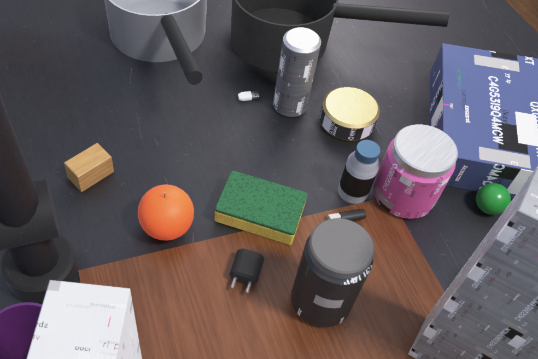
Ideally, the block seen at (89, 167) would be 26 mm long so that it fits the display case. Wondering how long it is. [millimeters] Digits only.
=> 63
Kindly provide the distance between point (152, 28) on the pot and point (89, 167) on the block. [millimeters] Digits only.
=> 262
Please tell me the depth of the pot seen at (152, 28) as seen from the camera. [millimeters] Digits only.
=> 947
